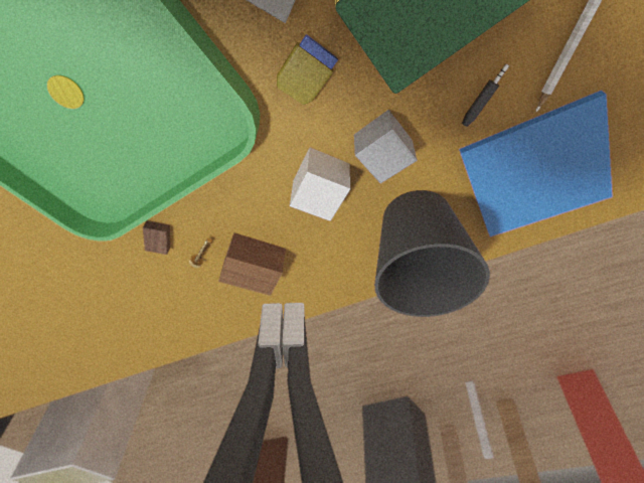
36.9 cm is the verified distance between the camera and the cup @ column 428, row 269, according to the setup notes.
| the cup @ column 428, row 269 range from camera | 36.9 cm |
